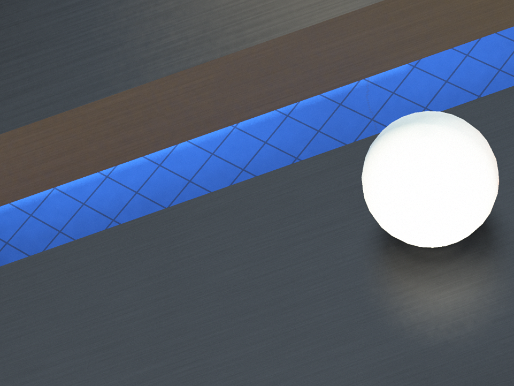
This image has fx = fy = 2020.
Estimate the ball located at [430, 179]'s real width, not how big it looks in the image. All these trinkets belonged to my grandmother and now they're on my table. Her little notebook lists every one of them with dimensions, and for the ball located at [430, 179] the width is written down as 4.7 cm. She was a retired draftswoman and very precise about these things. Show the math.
Real size = 4.7 cm (from the question)
There's nothing to calculate: the width is 4.7 cm.
